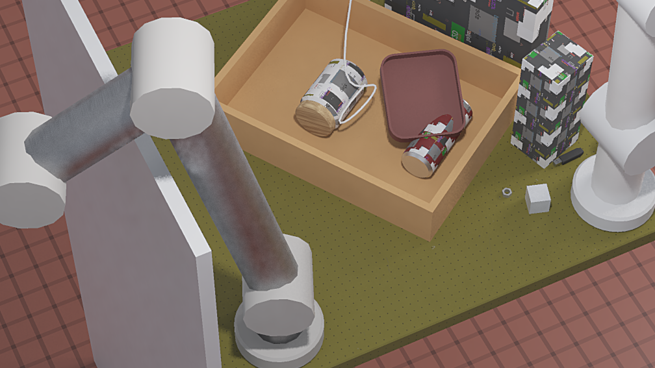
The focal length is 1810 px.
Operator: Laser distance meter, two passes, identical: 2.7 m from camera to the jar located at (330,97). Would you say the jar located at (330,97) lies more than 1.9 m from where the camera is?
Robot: Yes
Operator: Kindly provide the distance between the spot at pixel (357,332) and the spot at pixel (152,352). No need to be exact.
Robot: Roughly 0.4 m
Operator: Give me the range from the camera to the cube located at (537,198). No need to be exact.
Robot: Roughly 2.6 m
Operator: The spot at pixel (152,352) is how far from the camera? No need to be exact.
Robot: Roughly 2.8 m
